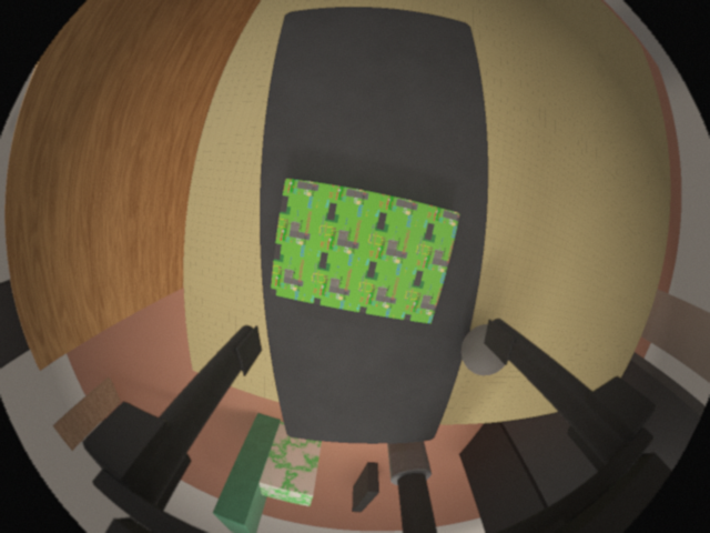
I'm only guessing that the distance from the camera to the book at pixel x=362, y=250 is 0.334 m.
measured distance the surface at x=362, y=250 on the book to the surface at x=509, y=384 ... 0.344 m
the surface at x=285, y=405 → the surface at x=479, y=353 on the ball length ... 0.294 m
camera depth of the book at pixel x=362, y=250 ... 0.239 m
